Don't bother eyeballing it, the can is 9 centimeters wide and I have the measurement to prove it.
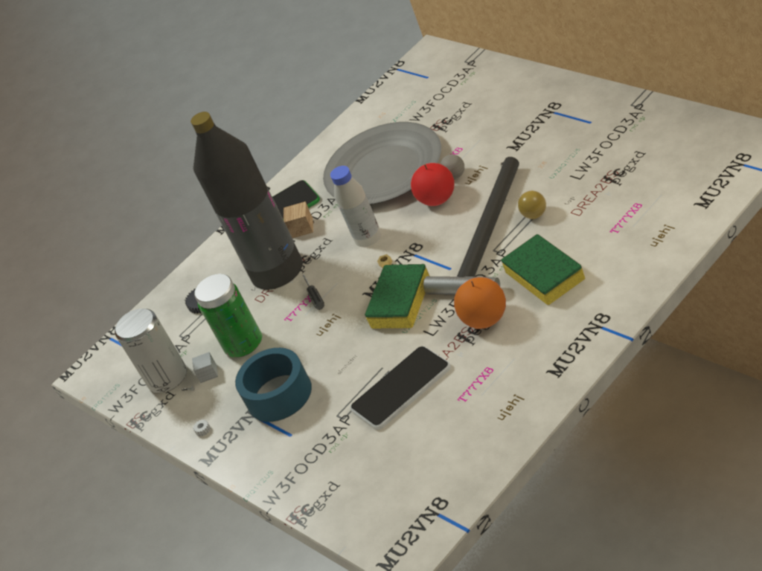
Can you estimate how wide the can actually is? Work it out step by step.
Actual size ≈ 9.0 cm (from the question)
There's nothing to calculate: the width is 9.0 cm.
